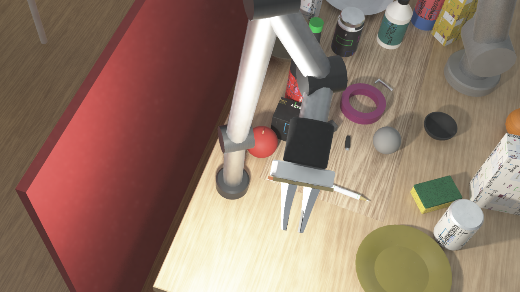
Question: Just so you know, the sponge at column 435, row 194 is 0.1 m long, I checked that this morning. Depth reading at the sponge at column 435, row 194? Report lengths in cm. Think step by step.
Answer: True span ≈ 10.0 cm (given)
Opposite edges: (414, 200), (457, 188)
Apparent span = √((457 - 414)² + (200 - 188)²) = 45 px
Focal length ≈ 600 px
Distance from the camera = focal length × true span / apparent span = 600 × 10.0 / 45 = 133.3 cm
